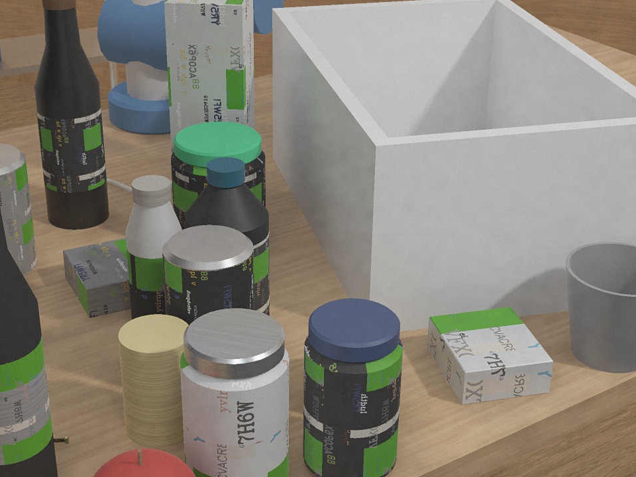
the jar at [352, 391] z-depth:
72.2 cm
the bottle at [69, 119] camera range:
104.5 cm
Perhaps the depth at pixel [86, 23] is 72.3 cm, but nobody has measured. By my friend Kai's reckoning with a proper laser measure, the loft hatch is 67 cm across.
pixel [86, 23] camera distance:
400.7 cm
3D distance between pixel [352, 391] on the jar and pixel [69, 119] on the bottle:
46 cm
